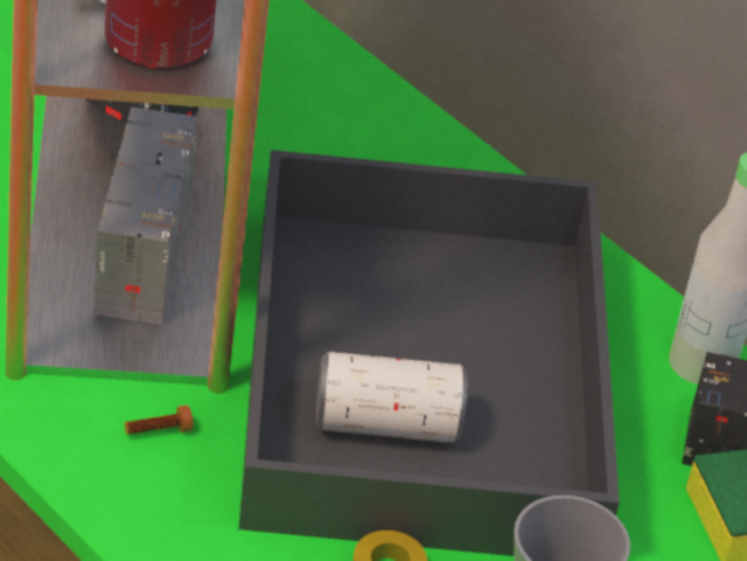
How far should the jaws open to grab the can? 0.06 metres
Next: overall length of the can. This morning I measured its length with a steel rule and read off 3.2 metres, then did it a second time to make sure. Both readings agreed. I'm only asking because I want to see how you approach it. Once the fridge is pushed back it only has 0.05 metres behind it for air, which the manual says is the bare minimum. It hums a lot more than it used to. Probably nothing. Roughly 0.12 metres. The 3.2 metres figure must have the wrong number or unit.
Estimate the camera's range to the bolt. 2.15 metres
